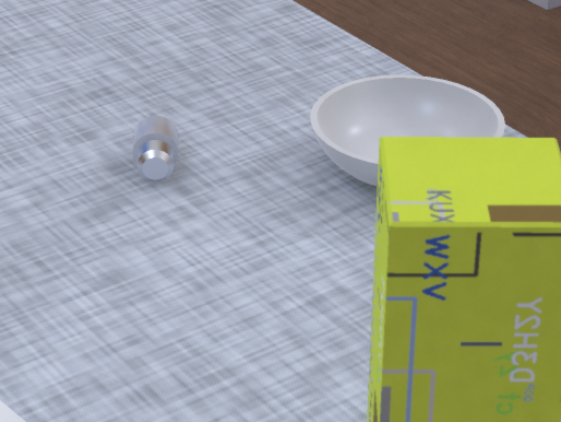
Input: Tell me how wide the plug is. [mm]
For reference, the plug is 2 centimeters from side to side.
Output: 20 millimeters
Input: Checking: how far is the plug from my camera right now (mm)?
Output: 733 millimeters
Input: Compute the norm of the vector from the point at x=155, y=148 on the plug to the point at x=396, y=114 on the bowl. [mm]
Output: 121 millimeters
